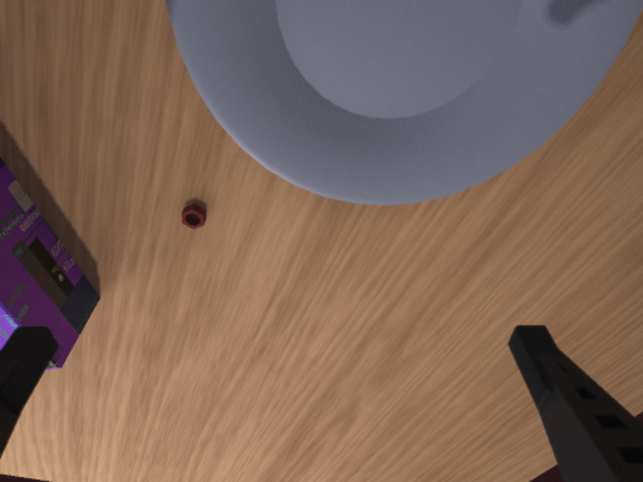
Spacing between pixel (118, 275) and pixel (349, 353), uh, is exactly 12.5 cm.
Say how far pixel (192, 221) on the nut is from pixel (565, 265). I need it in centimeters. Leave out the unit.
16.8

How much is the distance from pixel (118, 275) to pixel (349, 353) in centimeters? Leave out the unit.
12.5

